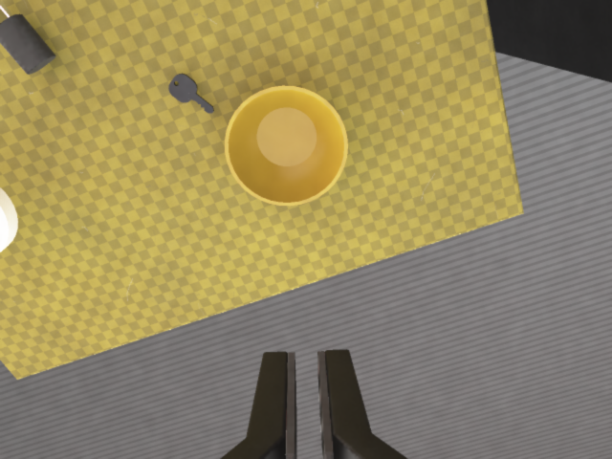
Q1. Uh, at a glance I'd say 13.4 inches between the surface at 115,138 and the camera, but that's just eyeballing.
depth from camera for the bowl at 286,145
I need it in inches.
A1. 16.7 inches

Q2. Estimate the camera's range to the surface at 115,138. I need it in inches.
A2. 16.6 inches

